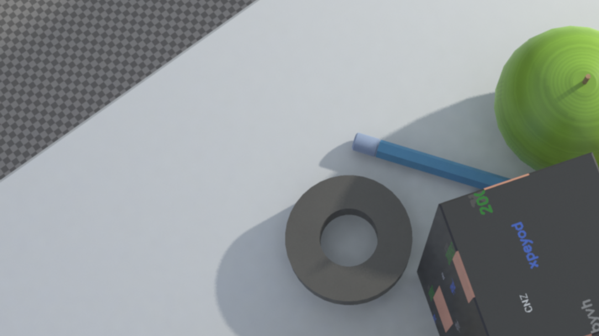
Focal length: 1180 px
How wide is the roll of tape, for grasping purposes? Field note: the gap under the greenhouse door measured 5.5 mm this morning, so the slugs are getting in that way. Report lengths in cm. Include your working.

Depth ≈ 64.1 cm
Edge pixels: (285, 240), (412, 240)
Span in the image = 412 - 285 = 127 px
Physical span = depth × span in the image / focal length = 64.1 × 127 / 1180 = 6.9 cm
